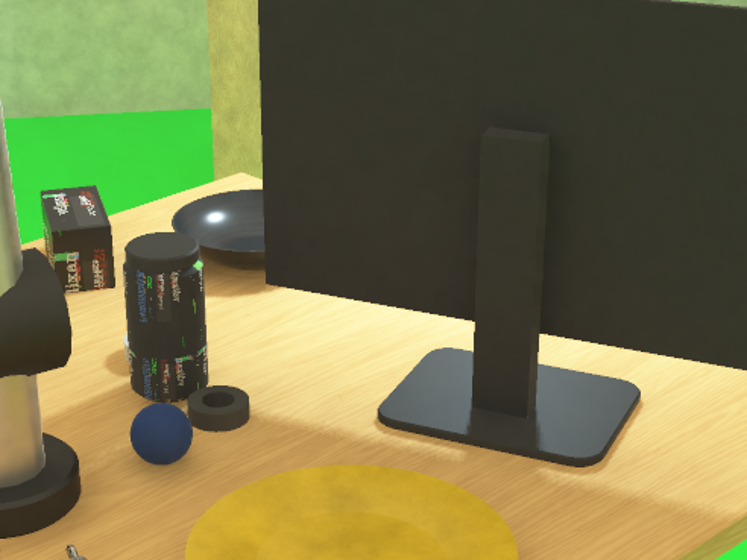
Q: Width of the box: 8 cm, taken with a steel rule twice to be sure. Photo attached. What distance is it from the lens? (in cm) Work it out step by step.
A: Actual span = 8.0 cm (as stated)
Edges: (44, 242), (111, 236)
Span in pixels = sqrt((111 - 44)^2 + (242 - 236)^2) = 67 px
Focal length: about 1660 px
Distance from the camera = focal length * actual span / span in pixels = 1660 * 8.0 / 67 = 198.2 cm
